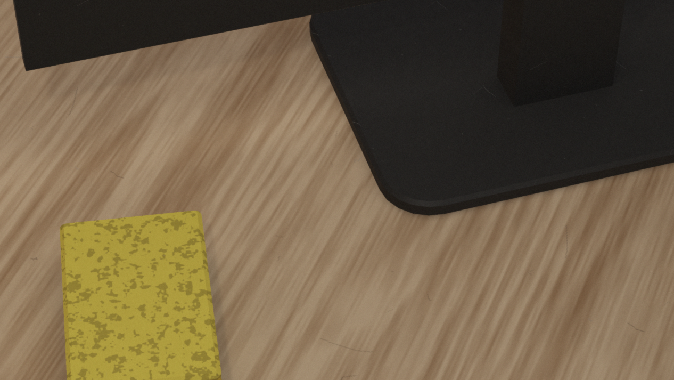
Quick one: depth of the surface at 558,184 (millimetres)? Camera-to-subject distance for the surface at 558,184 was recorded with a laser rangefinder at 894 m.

894 m can't be right. It looks like about 894 mm.

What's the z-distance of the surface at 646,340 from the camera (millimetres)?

Roughly 829 mm from the viewpoint.

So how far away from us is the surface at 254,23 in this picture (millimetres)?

869 mm, roughly.

